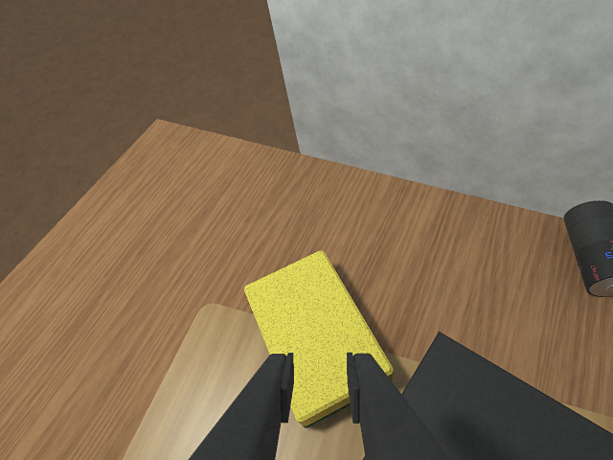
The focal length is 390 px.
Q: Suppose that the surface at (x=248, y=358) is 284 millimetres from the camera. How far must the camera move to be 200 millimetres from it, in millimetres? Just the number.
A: 84
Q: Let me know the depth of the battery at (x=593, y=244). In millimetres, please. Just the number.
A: 266
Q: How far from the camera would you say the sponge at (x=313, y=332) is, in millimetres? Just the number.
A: 260
